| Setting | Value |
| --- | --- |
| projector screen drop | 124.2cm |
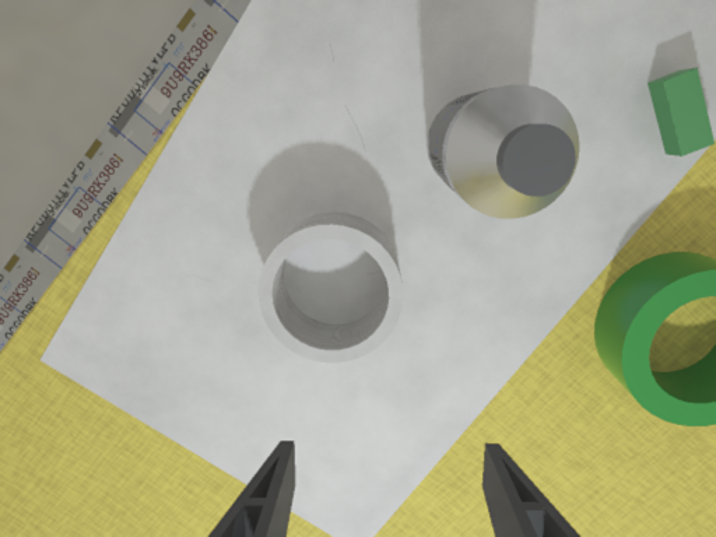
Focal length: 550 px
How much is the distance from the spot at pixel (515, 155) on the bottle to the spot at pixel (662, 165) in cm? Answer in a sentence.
A straight line from the spot at pixel (515, 155) on the bottle to the spot at pixel (662, 165) would be 20.5cm long.
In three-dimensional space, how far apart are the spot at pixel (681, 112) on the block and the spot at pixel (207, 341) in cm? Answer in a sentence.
The vector from the spot at pixel (681, 112) on the block to the spot at pixel (207, 341) has a length of 36.1cm.
